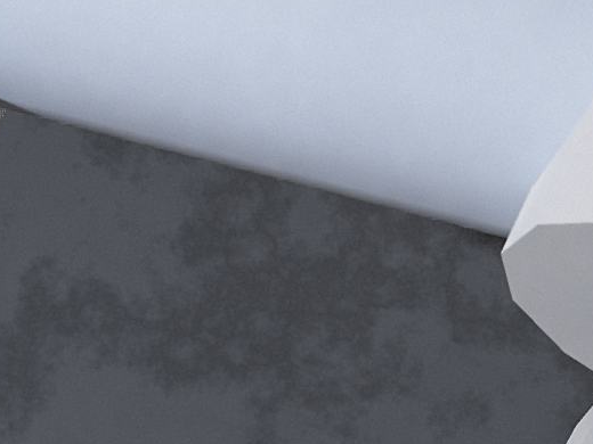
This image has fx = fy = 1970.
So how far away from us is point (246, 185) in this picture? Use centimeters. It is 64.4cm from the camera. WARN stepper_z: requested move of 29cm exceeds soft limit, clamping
64.4cm

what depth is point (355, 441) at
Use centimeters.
around 61.3cm

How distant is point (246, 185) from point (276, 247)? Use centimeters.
around 2.4cm

